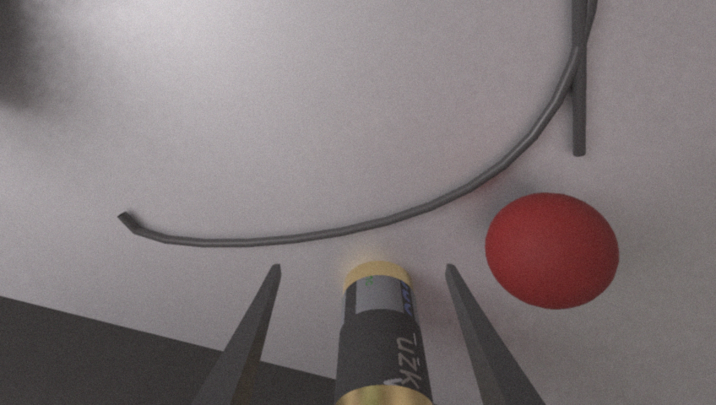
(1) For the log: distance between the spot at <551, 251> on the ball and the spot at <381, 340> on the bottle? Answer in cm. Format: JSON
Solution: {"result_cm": 10.1}
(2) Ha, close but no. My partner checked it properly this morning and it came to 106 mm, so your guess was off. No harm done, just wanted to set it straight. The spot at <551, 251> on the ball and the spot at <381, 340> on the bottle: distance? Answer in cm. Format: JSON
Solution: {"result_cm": 10.6}
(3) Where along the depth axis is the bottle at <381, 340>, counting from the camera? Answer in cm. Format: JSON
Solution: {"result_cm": 19.3}
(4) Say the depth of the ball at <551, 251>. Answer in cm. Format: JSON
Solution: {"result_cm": 16.9}
